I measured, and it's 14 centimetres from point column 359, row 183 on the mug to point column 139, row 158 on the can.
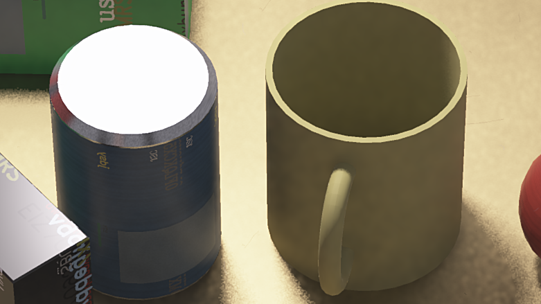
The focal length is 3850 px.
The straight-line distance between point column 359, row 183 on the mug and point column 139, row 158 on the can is 14 centimetres.
